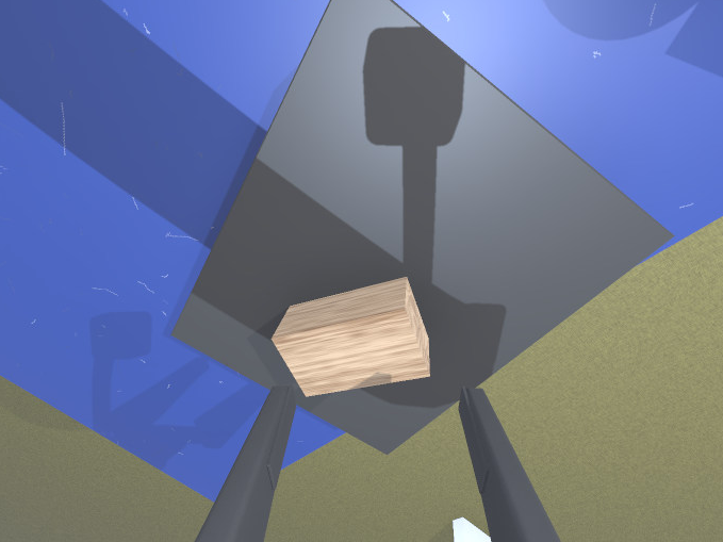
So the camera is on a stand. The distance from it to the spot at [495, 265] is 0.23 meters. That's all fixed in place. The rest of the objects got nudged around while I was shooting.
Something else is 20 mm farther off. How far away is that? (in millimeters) 250
